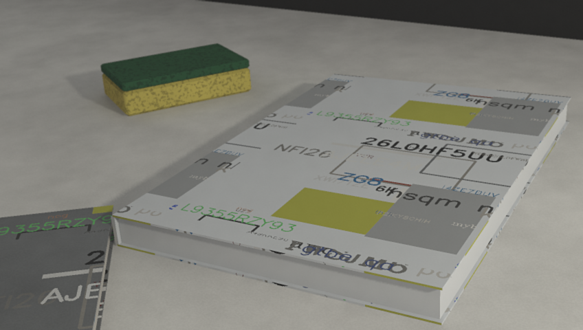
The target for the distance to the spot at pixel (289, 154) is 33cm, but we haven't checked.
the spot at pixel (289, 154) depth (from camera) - 42cm
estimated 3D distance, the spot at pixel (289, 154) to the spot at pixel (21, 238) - 14cm
